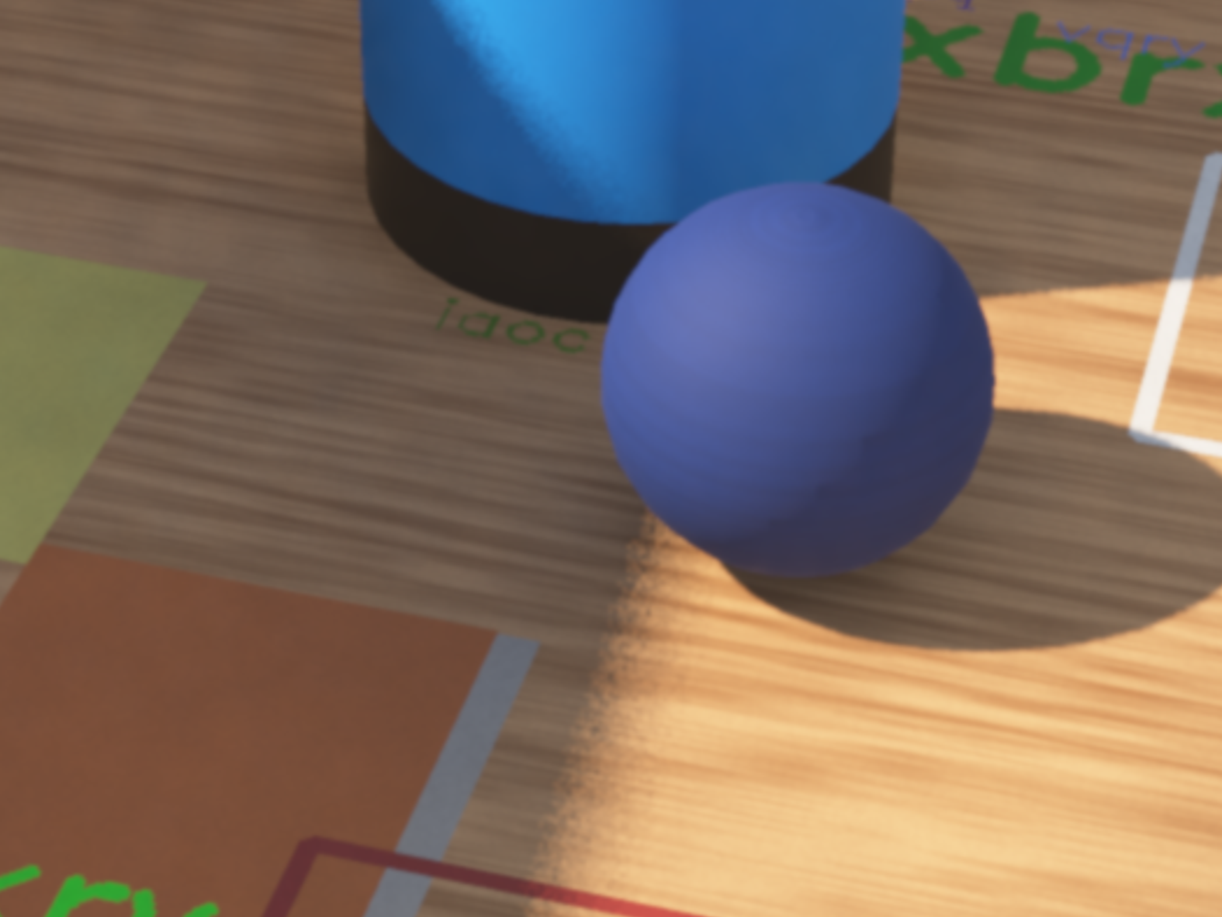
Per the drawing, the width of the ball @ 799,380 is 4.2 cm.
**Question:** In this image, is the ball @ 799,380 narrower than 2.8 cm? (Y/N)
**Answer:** N.

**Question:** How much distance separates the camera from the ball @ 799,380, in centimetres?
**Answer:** 39.3 cm.

